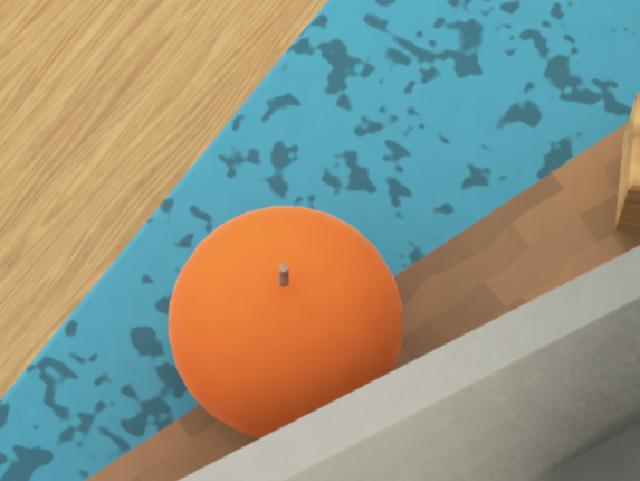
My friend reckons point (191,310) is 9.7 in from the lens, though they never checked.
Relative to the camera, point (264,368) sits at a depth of 20.6 in.
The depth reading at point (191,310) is 20.9 in.
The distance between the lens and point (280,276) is 20.4 in.
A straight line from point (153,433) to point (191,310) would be 2.1 in long.
